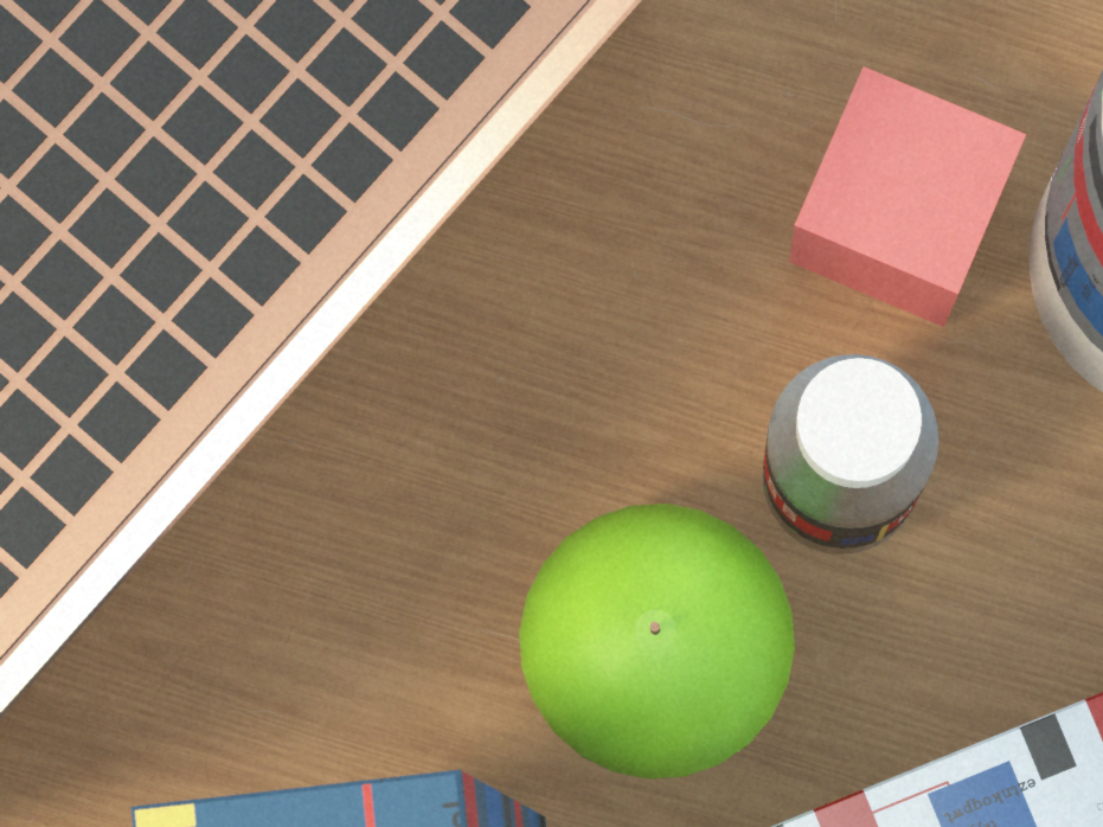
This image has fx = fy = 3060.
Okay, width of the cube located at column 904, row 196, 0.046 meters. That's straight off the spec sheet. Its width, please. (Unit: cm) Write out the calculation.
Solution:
Physical span ≈ 4.6 cm (from the question)
So the width is 4.6 cm.
